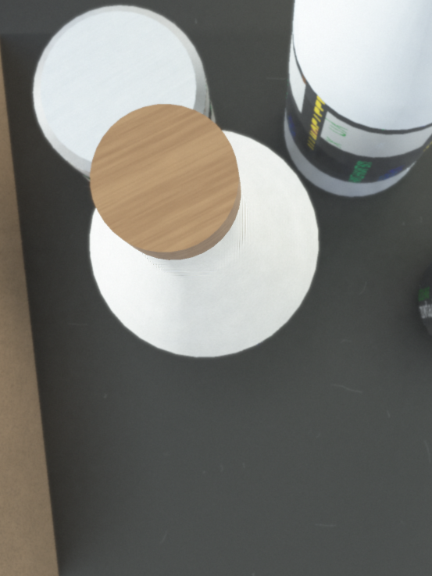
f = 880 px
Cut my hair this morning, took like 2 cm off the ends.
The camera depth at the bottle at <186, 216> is 18 cm.
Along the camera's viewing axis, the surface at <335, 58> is 29 cm out.
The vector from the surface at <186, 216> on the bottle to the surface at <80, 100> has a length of 22 cm.
